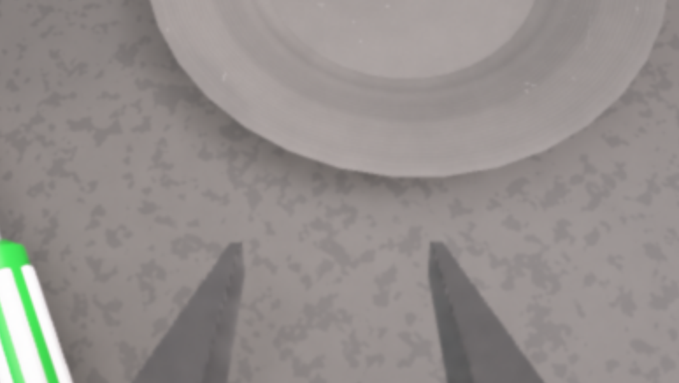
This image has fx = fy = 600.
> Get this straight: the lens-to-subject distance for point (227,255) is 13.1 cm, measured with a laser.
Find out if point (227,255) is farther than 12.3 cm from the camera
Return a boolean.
True
